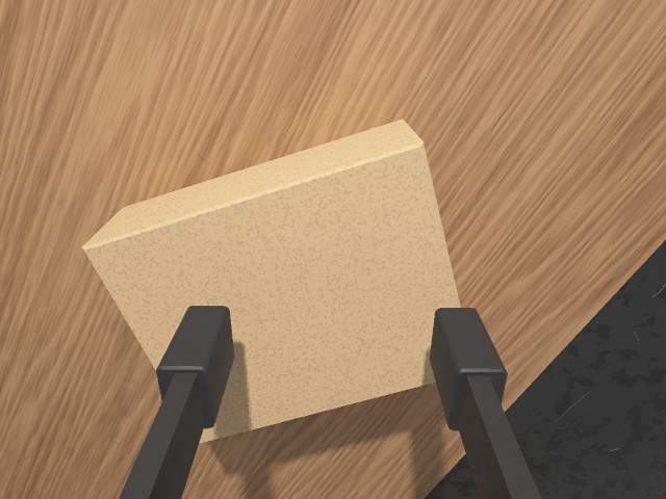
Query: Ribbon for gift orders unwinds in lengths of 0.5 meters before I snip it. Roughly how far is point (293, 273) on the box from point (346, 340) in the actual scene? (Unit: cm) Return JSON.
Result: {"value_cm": 2.8}
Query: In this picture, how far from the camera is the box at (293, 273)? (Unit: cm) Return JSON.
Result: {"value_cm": 13.4}
